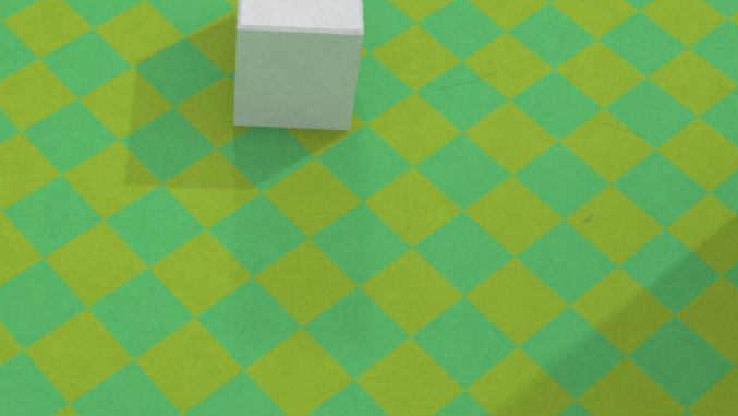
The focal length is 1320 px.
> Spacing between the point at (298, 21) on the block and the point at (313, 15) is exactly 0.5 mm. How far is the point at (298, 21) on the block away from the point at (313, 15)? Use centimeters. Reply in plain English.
0.5 mm can't be right. It looks like about 0.5 centimeters.
